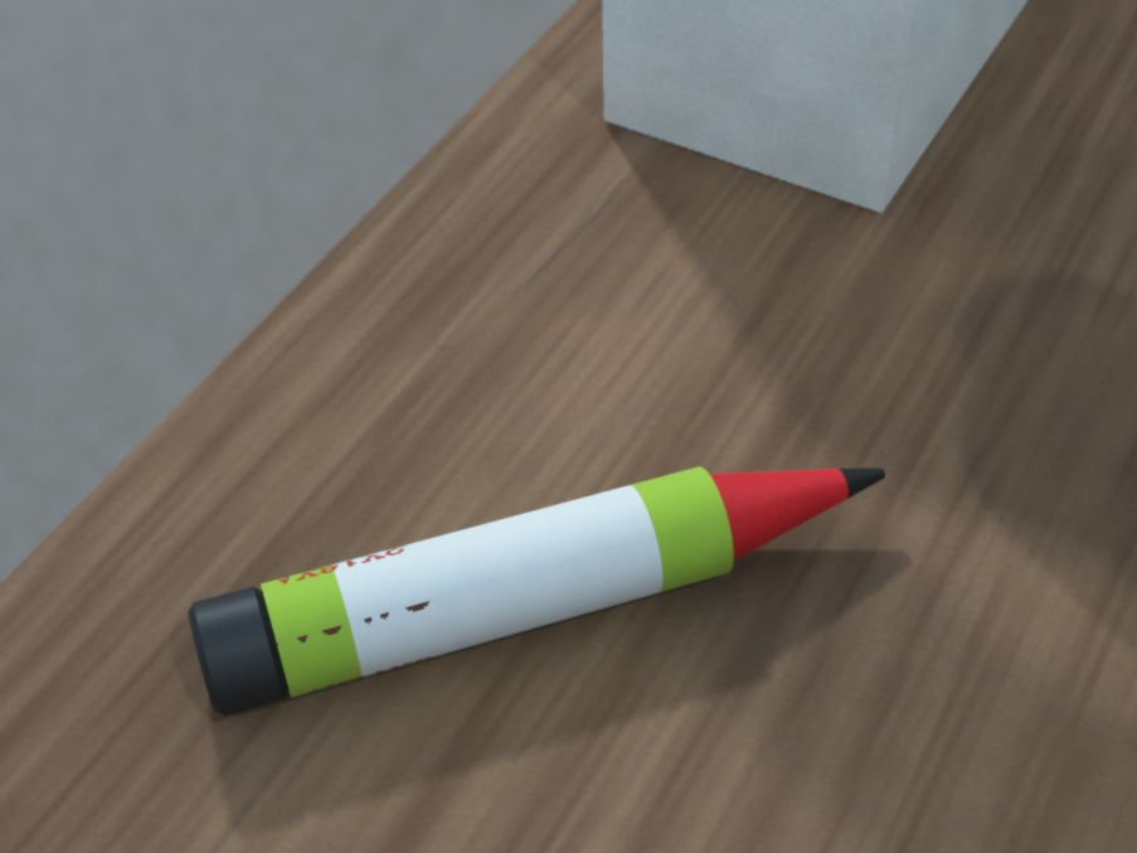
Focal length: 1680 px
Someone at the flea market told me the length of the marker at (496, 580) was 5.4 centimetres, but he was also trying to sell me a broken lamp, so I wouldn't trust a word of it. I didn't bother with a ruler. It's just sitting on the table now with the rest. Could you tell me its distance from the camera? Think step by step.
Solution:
Physical size ≈ 9.9 cm
Edges: (199, 662), (882, 467)
Size in the image = √((882 − 199)² + (662 − 467)²) = 710 px
Depth = focal length × physical size / size in the image = 1680 × 9.9 / 710 = 23.4 cm
